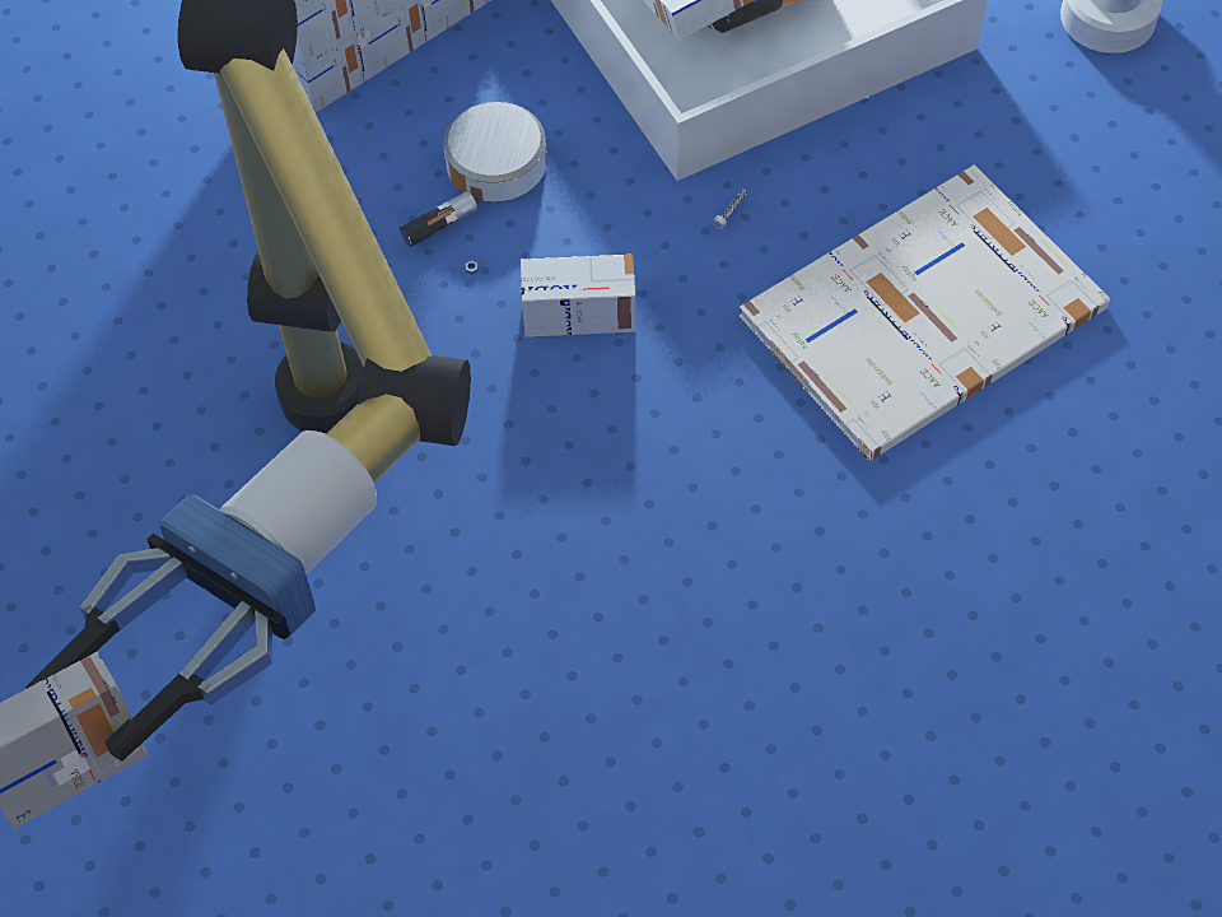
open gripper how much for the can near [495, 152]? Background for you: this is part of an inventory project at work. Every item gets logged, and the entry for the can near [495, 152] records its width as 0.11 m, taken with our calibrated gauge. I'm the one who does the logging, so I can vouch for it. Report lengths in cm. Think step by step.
Real span = 11.0 cm (from the question)
So the width is 11.0 cm.
